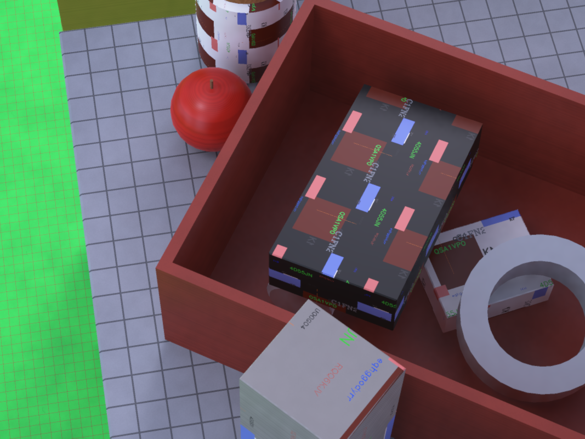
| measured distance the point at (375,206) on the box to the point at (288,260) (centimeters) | 7.8 |
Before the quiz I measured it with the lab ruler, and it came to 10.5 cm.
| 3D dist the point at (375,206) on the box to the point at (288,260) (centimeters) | 10.5 |
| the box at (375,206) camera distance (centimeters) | 141.1 |
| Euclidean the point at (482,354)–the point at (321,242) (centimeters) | 18.7 |
